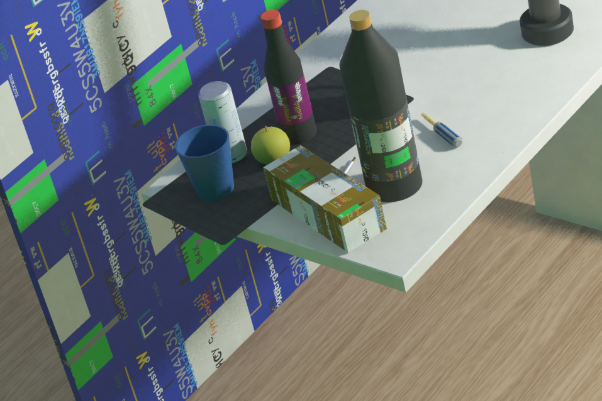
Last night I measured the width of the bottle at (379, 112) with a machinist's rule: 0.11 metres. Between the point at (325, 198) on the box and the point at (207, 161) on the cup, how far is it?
0.28 metres

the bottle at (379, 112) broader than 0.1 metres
Yes

